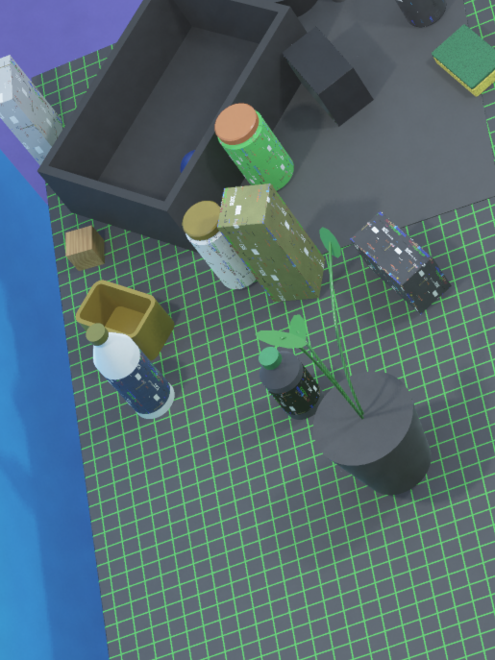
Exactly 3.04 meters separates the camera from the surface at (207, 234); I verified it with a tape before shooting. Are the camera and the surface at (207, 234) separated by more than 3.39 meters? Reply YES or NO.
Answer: NO
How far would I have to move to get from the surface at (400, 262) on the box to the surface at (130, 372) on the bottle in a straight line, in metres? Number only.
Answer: 0.31
